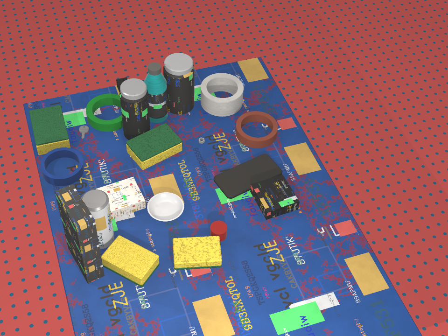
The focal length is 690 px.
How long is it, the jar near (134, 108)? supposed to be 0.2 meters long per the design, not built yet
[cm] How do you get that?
Distance from the camera ≈ 152.7 cm
Endpoints: (132, 78), (138, 135)
Span in the image = √((138 - 132)² + (135 - 78)²) = 57 px
True span = distance from the camera · span in the image / focal length = 152.7 · 57 / 690 = 12.6 cm
